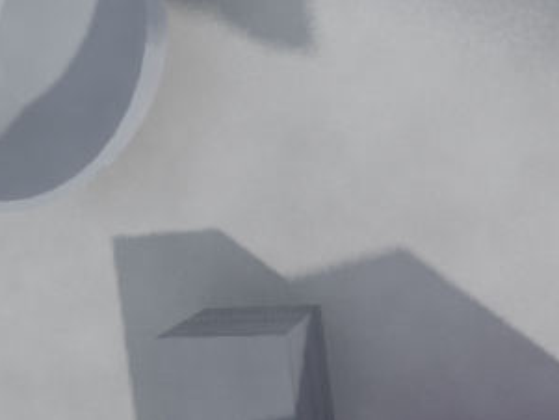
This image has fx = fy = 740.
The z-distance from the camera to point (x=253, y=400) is 18.6 cm.
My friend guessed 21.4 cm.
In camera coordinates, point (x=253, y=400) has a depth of 18.6 cm.
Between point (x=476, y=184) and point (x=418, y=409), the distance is 6.2 cm.
